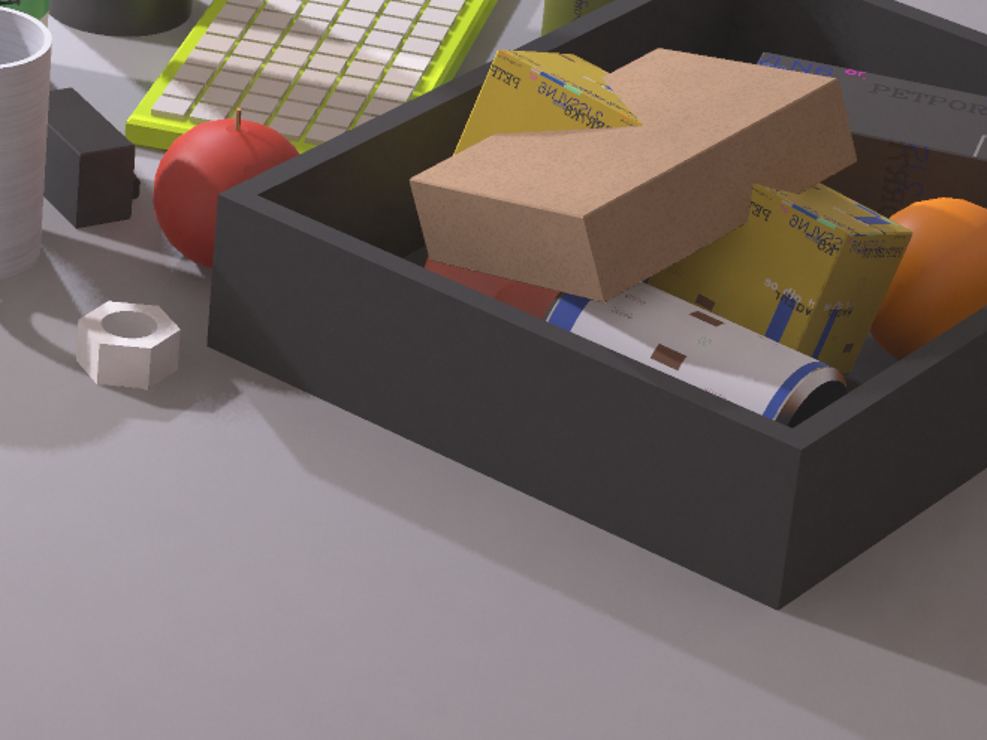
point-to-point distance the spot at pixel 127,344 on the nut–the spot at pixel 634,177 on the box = 23 centimeters
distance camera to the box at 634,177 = 187 centimeters
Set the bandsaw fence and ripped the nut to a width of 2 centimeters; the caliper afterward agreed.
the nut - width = 2 centimeters
